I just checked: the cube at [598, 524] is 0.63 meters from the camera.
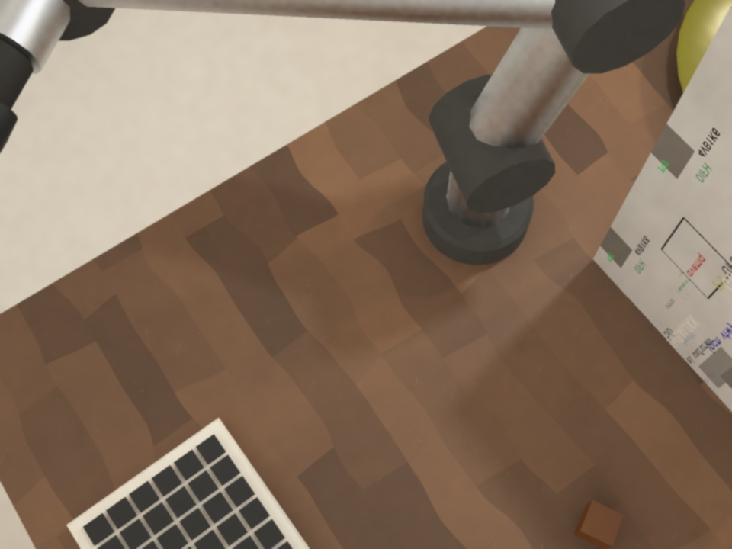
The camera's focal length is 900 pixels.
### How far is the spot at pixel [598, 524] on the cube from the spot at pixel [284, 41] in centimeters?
130.9 centimeters

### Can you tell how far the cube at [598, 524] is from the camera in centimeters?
63 centimeters

